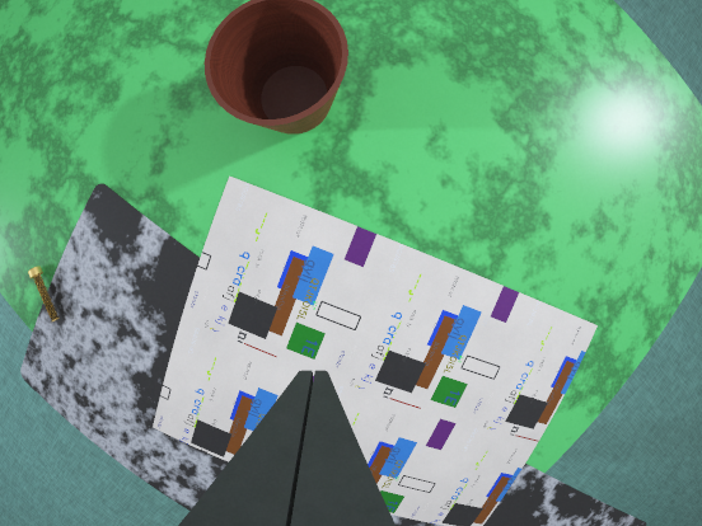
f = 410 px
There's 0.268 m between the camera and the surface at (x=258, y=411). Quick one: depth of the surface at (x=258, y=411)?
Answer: 0.268 m
